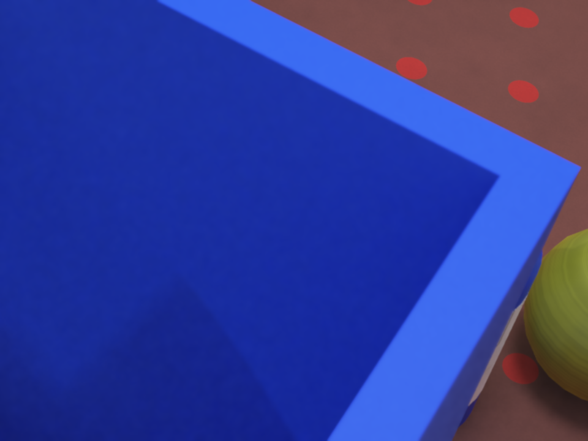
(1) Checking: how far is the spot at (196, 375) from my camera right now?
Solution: Close to 401 mm.
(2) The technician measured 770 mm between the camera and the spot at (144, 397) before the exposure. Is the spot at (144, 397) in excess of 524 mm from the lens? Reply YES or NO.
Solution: YES
